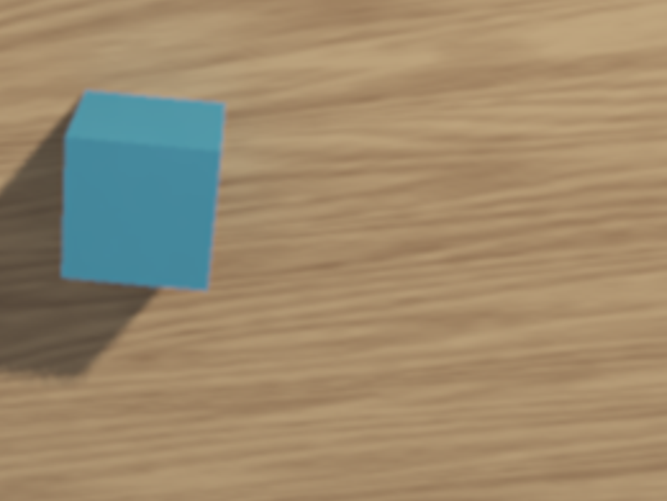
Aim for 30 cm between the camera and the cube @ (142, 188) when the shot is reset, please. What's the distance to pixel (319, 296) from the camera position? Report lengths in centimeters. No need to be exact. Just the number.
26
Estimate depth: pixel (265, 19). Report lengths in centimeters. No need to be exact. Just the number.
24
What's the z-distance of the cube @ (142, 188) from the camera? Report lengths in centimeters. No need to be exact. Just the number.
22
